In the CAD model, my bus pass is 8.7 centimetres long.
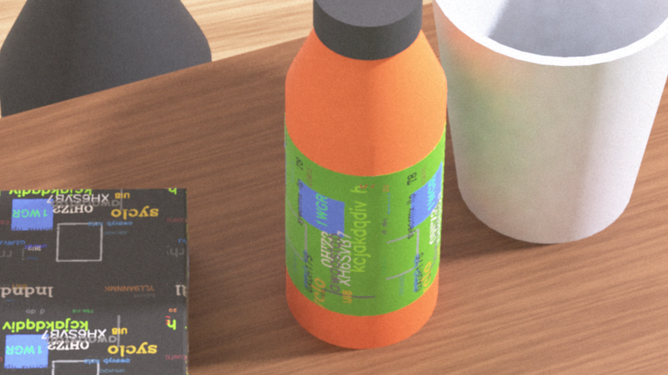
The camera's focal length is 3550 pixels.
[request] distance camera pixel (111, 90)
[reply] 111.4 centimetres
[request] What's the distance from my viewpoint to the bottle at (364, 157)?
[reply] 98.3 centimetres
